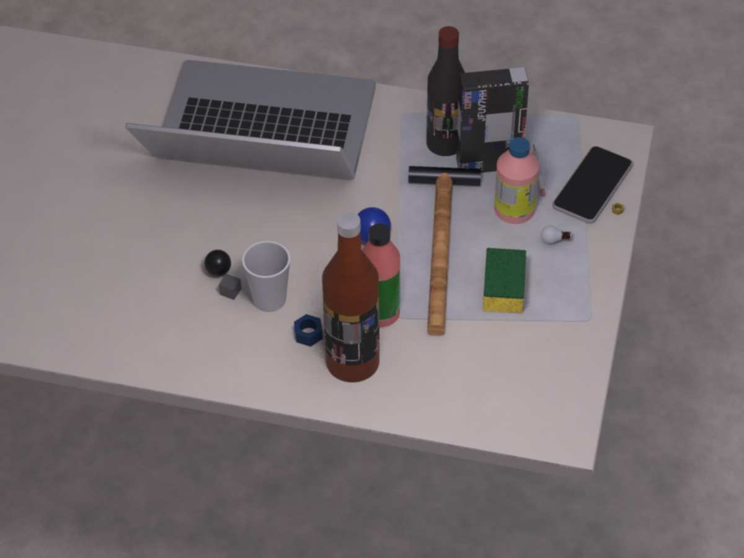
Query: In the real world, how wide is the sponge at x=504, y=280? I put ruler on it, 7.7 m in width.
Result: About 0.06 m, going by the photo. Is 7.7 m a typo?
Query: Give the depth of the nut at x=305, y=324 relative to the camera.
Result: 2.59 m
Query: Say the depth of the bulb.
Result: 2.67 m
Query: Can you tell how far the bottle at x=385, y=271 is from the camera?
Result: 2.5 m
